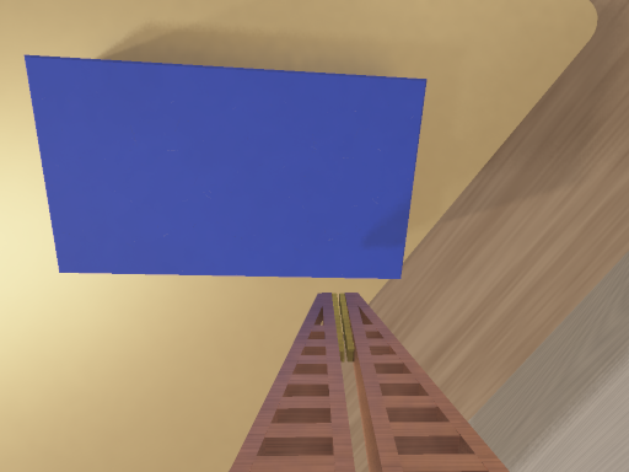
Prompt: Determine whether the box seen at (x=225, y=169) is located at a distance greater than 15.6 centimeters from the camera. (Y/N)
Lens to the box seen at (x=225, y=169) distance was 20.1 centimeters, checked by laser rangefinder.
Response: Y

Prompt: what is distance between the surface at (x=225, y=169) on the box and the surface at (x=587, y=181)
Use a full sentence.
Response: From the surface at (x=225, y=169) on the box to the surface at (x=587, y=181) it is 24.8 centimeters.

